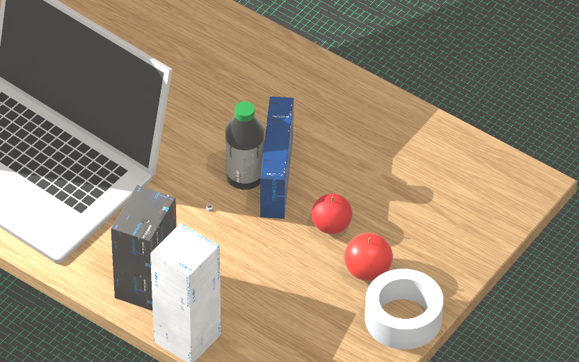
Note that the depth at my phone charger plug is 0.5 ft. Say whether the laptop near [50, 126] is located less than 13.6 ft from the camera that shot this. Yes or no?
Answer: No
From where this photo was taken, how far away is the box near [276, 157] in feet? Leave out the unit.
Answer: 15.7
